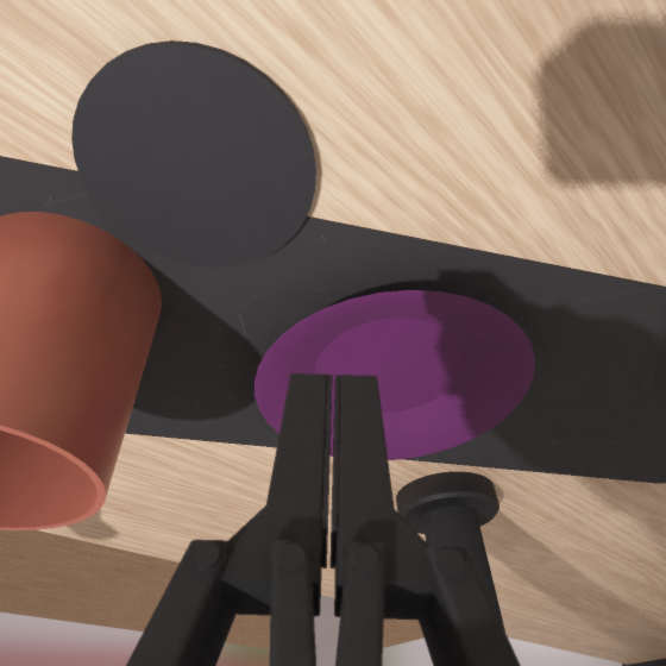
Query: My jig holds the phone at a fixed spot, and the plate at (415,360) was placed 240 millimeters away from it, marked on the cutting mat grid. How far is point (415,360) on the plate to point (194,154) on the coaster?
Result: About 140 millimeters.
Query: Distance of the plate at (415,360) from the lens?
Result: 240 millimeters.
